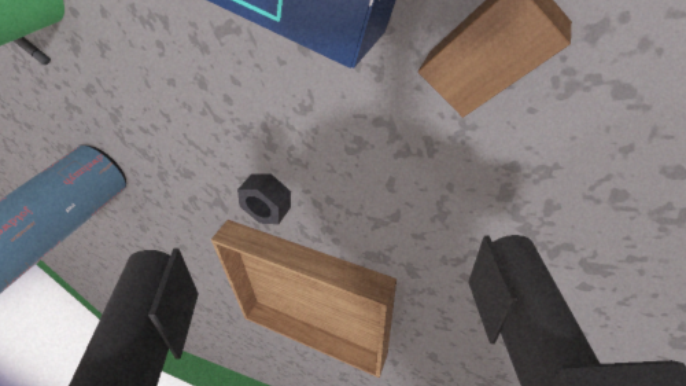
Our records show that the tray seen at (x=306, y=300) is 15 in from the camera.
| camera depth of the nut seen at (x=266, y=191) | 10.4 in |
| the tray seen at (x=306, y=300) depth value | 15 in |
